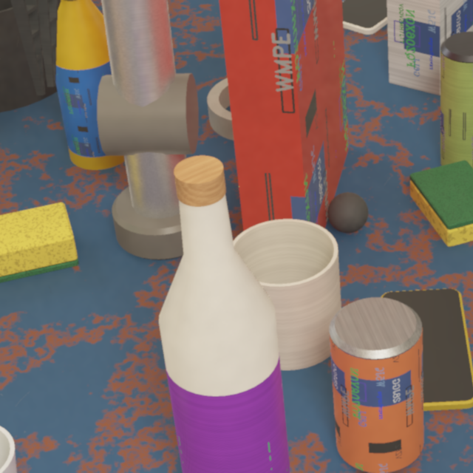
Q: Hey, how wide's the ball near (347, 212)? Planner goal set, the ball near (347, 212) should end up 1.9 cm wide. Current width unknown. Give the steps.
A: Depth ≈ 128.6 cm
Edge pixels: (327, 212), (367, 212)
Size in the image = 367 - 327 = 40 px
Focal length ≈ 1430 px
Physical size = depth · size in the image / focal length = 128.6 · 40 / 1430 = 3.6 cm
